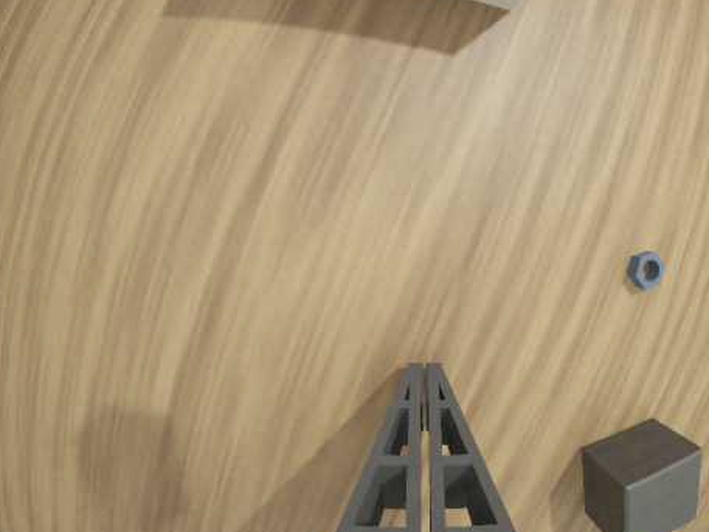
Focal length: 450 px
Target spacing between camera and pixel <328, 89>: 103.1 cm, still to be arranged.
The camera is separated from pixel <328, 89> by 14.1 cm.
